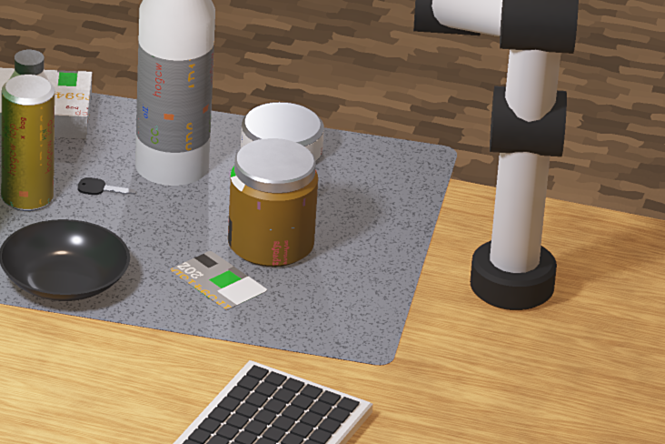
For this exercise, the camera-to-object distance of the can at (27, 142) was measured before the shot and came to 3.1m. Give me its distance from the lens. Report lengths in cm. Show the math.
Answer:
Distance ~ 310.0 cm (as stated)
There's nothing to calculate: the depth is 310.0 cm.
